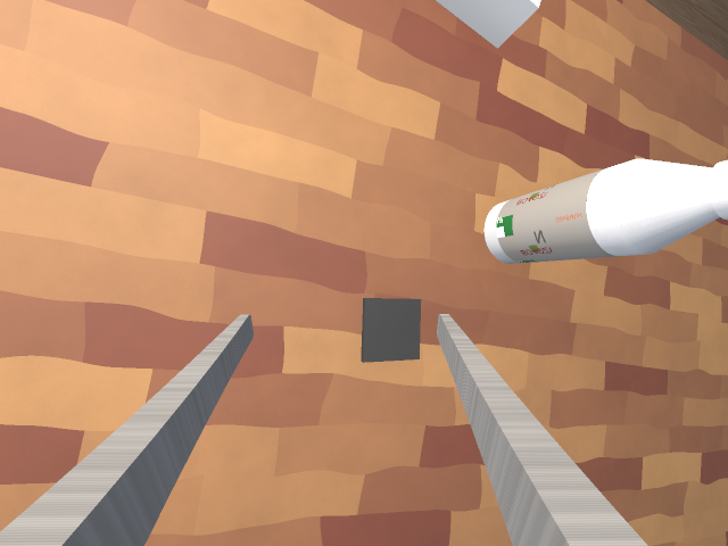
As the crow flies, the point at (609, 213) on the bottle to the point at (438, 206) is 118 millimetres.
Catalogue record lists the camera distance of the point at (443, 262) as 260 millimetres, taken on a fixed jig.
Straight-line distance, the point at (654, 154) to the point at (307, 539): 542 millimetres.
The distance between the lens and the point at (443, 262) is 260 millimetres.
